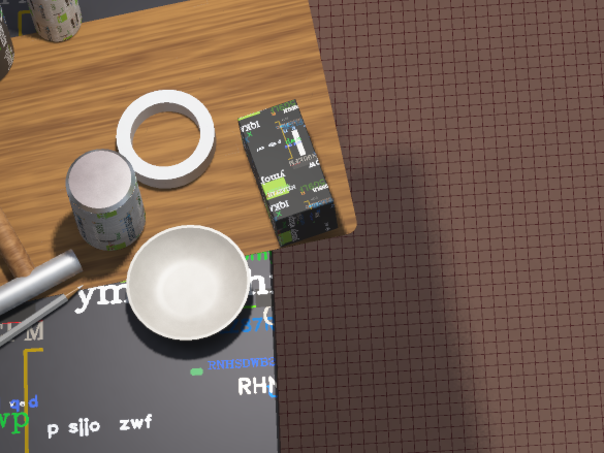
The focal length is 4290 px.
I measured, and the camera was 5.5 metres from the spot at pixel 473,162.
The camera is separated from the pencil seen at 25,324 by 4.58 metres.
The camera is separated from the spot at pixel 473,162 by 5.5 metres.
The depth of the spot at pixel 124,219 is 4.55 metres.
